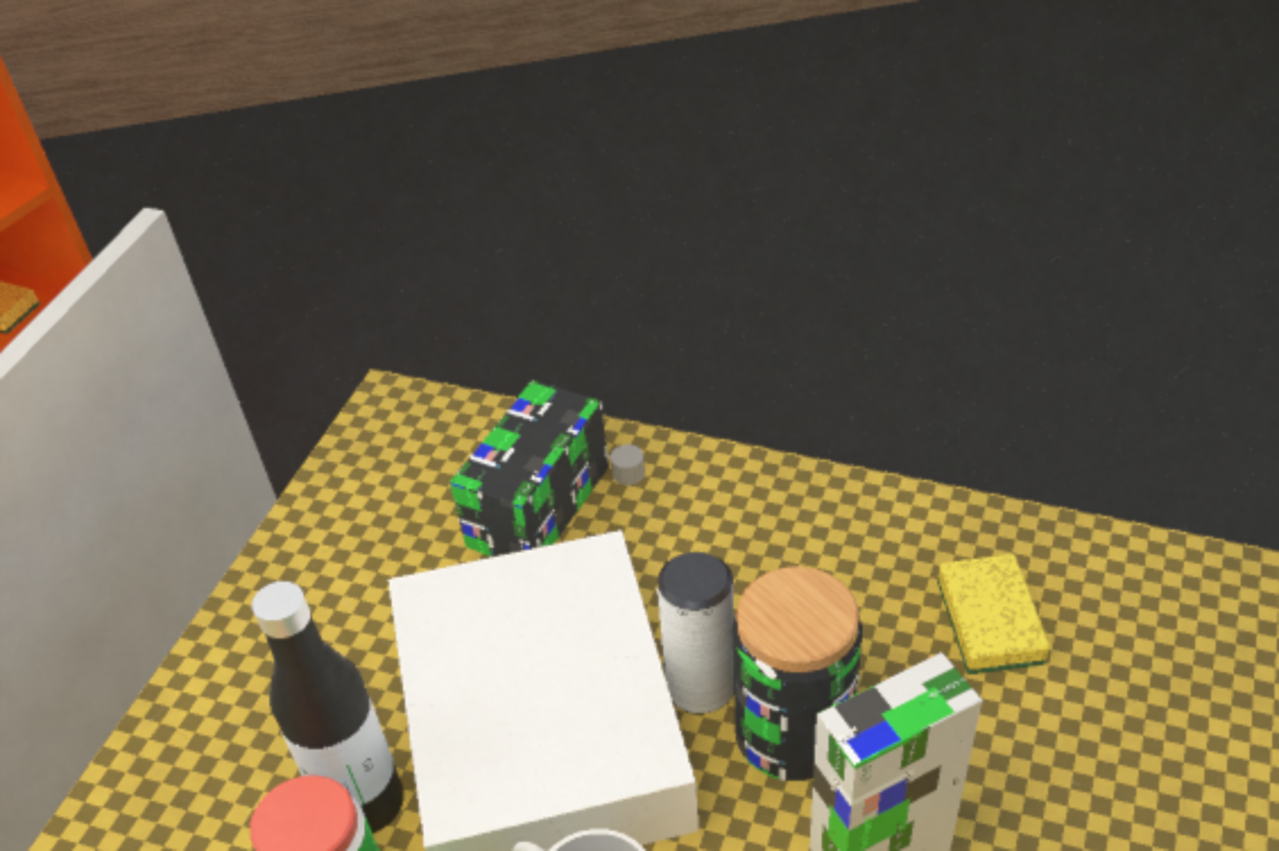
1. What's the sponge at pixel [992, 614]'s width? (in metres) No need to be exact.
0.07 meters or so.
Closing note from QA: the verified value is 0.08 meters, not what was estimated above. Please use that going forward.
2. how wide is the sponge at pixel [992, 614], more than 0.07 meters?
yep
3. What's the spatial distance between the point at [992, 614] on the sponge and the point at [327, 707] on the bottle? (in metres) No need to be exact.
0.61 meters
